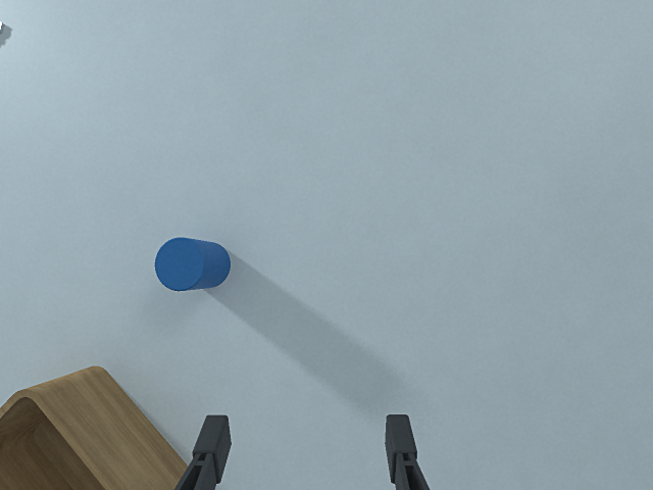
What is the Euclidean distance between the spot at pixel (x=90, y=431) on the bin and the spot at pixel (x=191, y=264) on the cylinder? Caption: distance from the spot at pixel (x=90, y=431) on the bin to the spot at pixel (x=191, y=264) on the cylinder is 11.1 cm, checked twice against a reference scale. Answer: 11.1 cm
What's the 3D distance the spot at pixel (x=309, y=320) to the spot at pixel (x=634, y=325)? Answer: 19.2 cm
